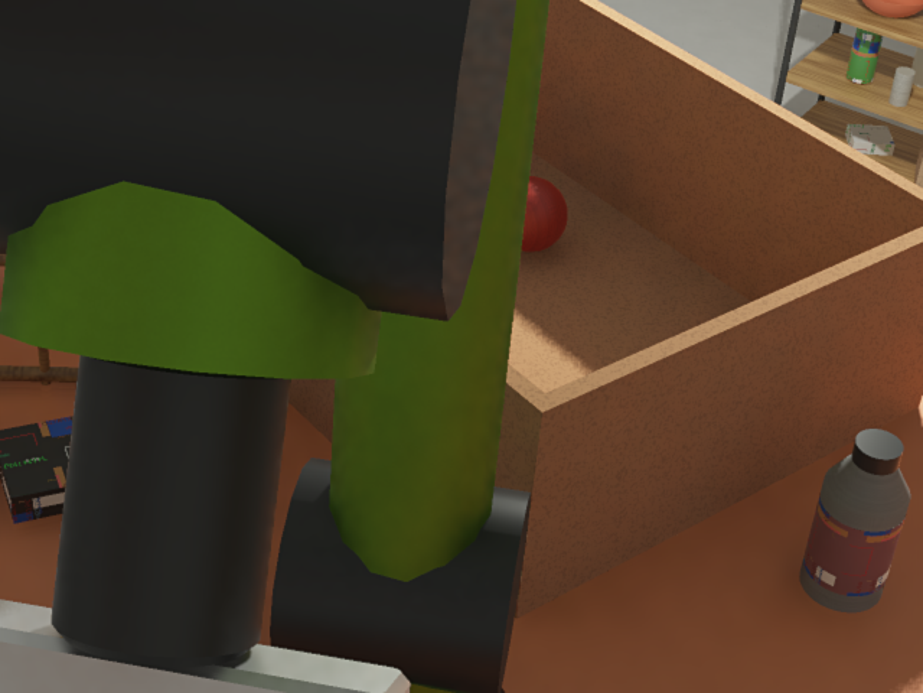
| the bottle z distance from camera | 1080 mm |
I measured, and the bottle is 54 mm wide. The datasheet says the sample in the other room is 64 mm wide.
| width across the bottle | 54 mm |
